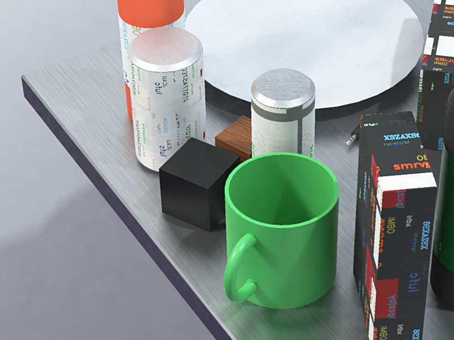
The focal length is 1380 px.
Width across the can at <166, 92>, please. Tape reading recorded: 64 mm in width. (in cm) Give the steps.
True size ≈ 6.4 cm (given)
No estimate is needed, so the answer is 6.4 cm.
